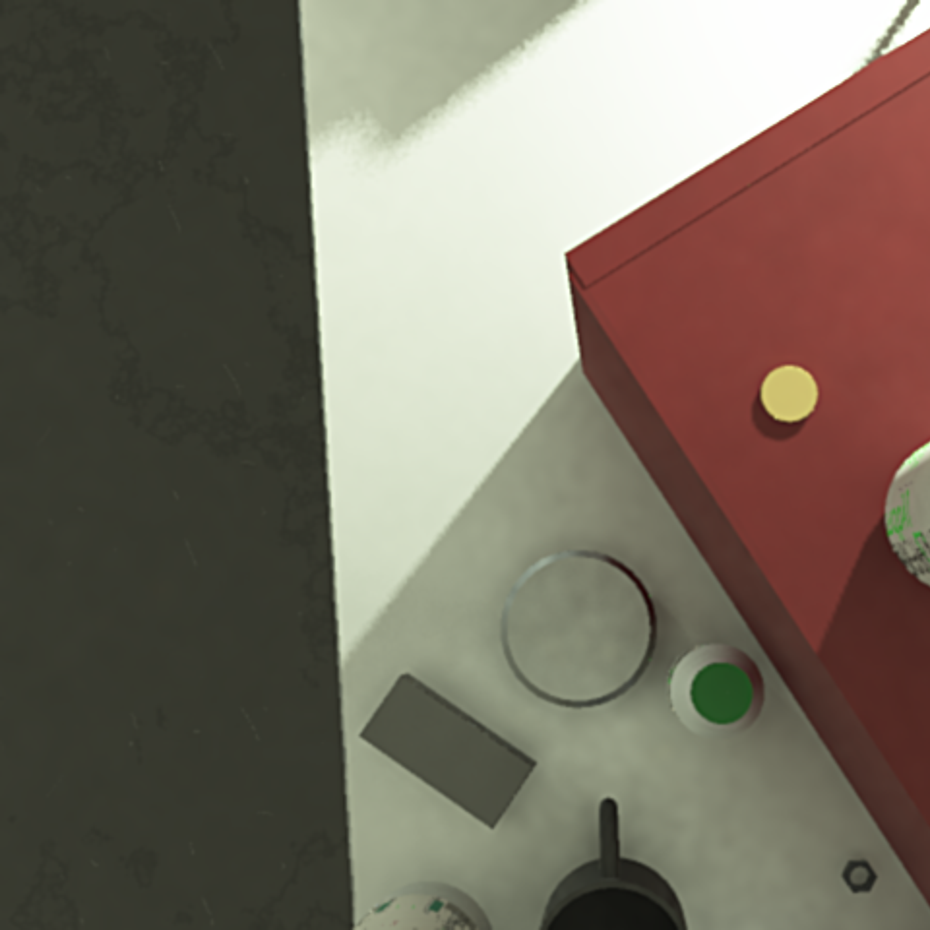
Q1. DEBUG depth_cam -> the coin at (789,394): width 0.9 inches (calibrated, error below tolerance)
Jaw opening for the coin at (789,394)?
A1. 0.9 inches

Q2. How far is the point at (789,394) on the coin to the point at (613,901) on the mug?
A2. I get 12.8 inches.

